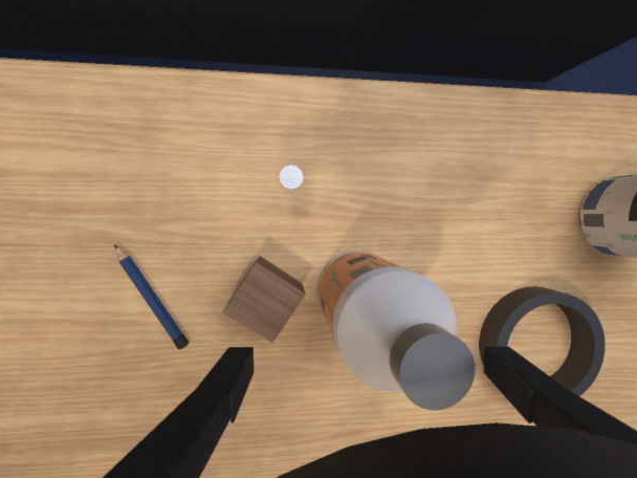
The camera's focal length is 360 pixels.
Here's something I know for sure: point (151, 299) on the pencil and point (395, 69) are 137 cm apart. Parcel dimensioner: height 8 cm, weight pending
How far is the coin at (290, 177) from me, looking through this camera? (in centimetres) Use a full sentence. The camera sees the coin at (290, 177) at a depth of 34.9 centimetres.
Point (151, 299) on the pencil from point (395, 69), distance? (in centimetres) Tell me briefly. Straight-line distance, point (151, 299) on the pencil to point (395, 69): 137 centimetres.
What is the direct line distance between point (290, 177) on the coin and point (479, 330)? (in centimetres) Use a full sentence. The 3D distance between point (290, 177) on the coin and point (479, 330) comes to 25.5 centimetres.
